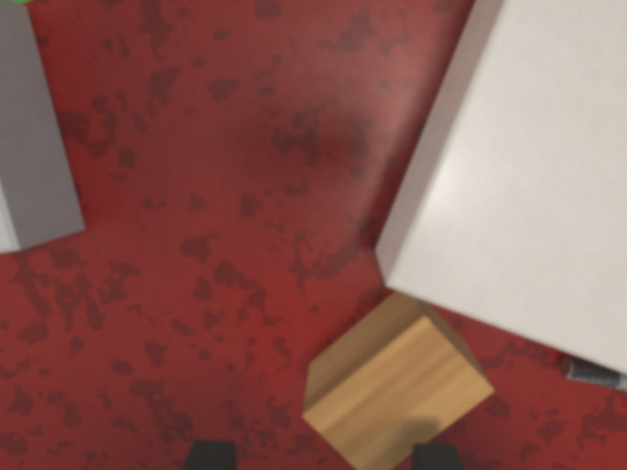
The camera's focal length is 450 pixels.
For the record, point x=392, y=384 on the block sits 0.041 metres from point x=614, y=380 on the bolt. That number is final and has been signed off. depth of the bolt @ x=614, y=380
0.075 metres

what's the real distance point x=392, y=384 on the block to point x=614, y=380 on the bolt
0.041 metres

